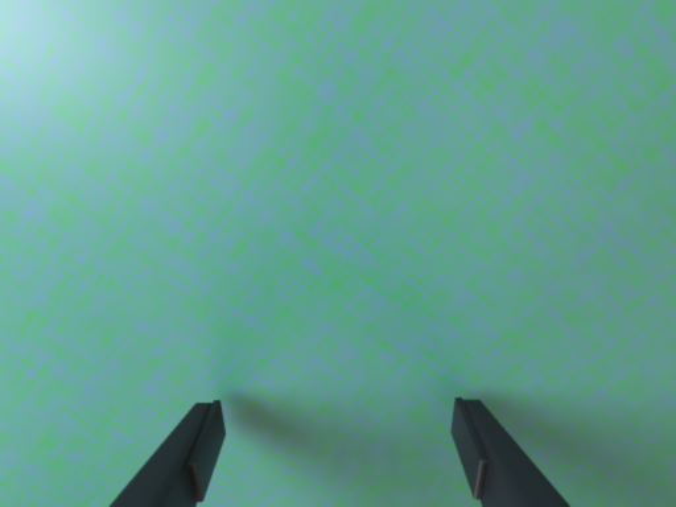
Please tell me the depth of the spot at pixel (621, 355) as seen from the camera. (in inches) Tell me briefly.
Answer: I'd say 4.3 inches.
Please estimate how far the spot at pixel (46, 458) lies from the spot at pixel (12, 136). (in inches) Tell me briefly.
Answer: 4.2 inches or so.
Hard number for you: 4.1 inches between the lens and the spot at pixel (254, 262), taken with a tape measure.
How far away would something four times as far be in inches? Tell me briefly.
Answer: It works out to 16.4 inches.
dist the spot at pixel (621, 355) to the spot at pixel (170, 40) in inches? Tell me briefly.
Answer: I get 5.9 inches.
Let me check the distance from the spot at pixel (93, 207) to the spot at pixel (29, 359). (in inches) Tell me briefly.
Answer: 2.3 inches
